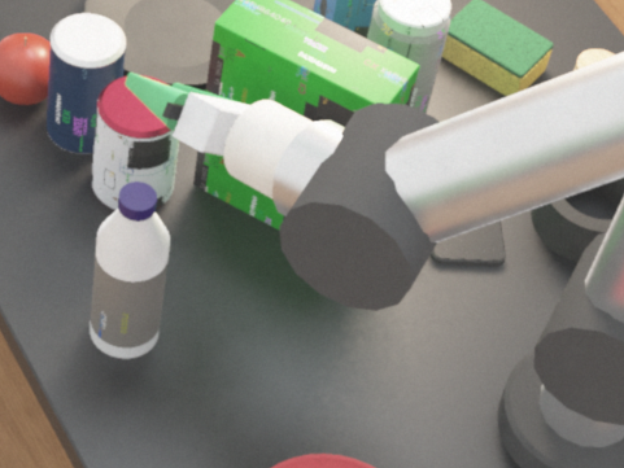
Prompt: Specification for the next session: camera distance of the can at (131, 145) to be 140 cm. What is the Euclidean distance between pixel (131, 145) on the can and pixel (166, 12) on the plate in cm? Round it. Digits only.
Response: 28

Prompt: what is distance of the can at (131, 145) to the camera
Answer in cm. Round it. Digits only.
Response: 166

